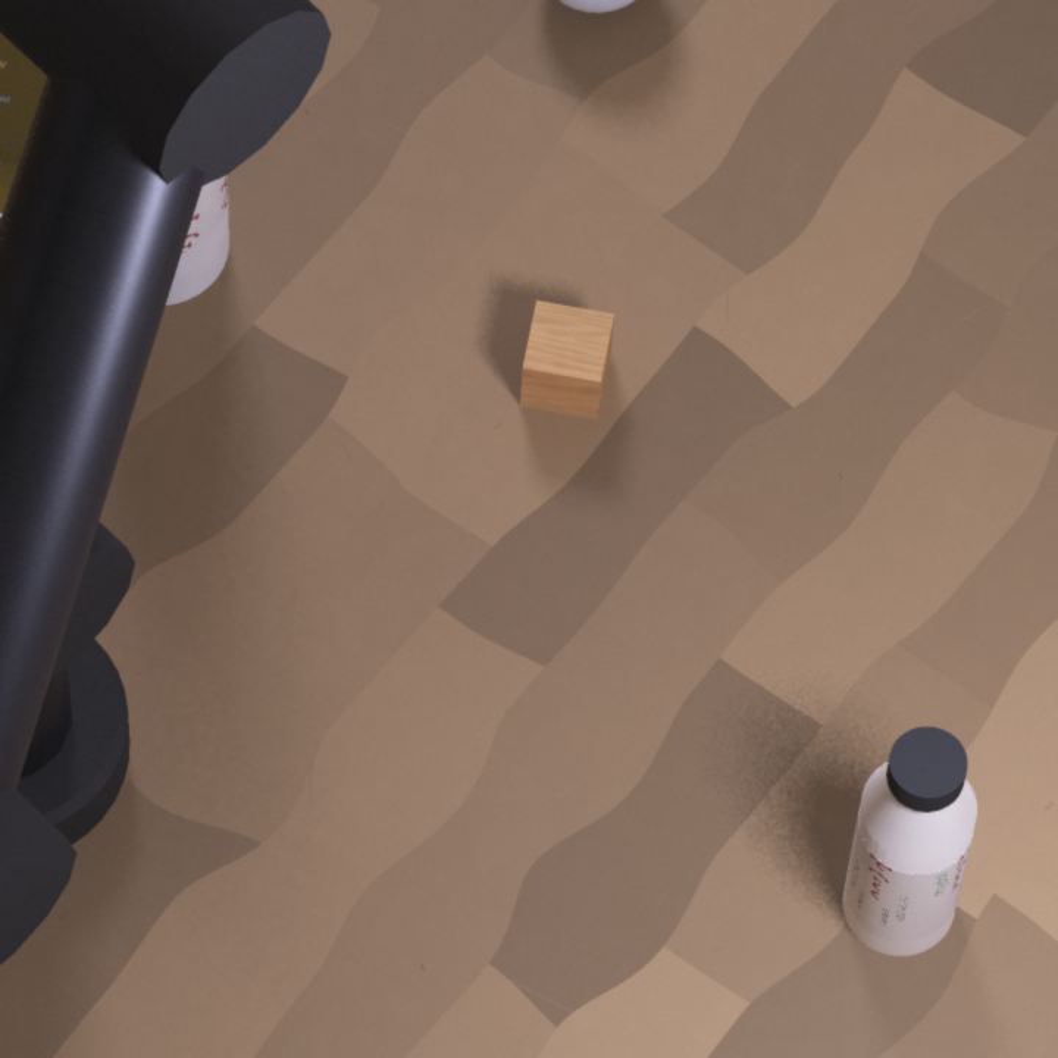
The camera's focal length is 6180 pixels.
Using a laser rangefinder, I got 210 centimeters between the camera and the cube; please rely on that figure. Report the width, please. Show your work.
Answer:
Depth ~ 210.0 cm, as given
Edge pixels: (526, 353), (607, 367)
Size in the image = sqrt((607 - 526)**2 + (367 - 353)**2) = 82 px
Real size = depth * size in the image / focal length = 210.0 * 82 / 6180 = 2.8 cm
